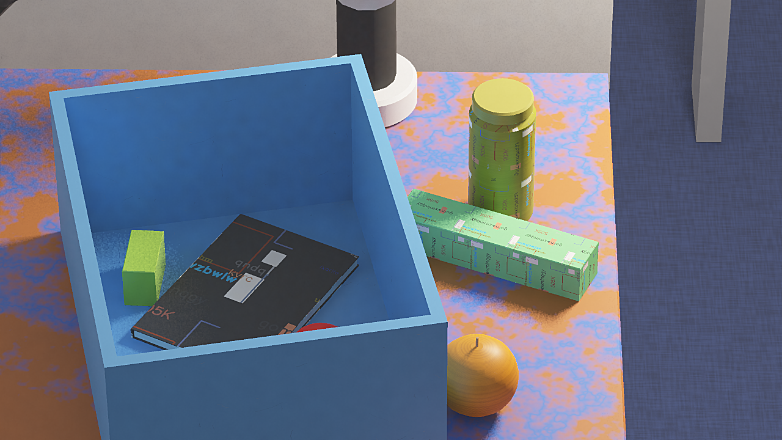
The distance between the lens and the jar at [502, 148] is 3.27 m.
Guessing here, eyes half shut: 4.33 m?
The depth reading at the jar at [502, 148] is 3.27 m.
